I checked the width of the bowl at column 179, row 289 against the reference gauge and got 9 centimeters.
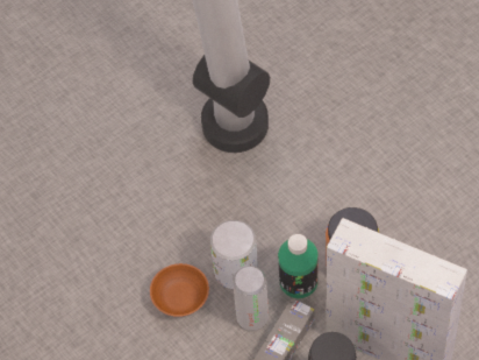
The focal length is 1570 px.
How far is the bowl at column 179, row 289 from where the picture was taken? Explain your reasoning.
Physical size = 9.0 cm (as stated)
Edge pixels: (150, 290), (208, 290)
Apparent size = 208 − 150 = 58 px
Depth = focal length × physical size / apparent size = 1570 × 9.0 / 58 = 243.6 cm
